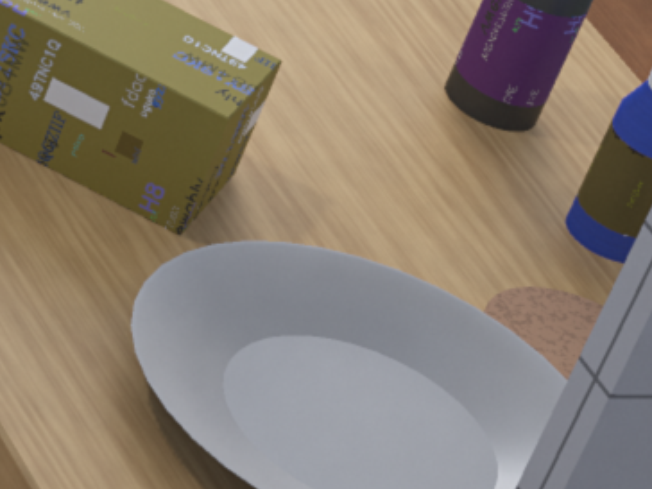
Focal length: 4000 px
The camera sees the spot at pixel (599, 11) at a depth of 4.34 m.
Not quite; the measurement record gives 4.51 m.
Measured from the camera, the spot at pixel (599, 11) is 4.51 m away.
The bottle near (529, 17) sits 2.01 m from the camera.
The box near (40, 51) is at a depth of 1.82 m.
